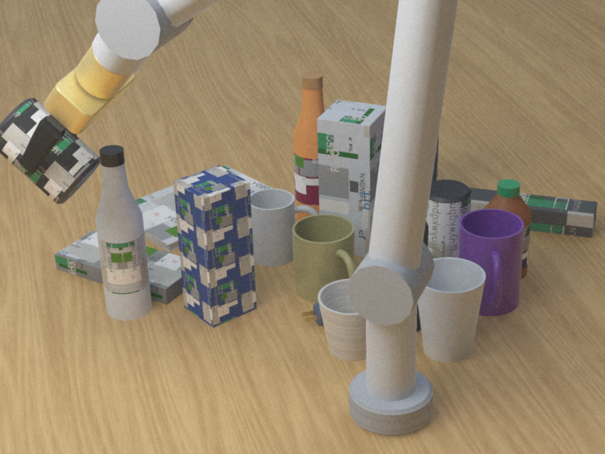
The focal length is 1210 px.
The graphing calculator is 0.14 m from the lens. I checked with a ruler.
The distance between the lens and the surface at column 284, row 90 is 2.29 m.
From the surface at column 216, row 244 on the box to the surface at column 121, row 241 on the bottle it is 0.12 m.
